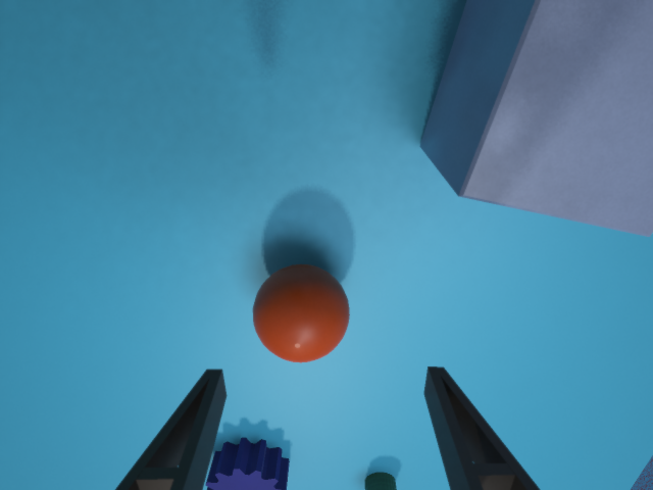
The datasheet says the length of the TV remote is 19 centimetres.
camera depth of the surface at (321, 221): 16.7 centimetres.
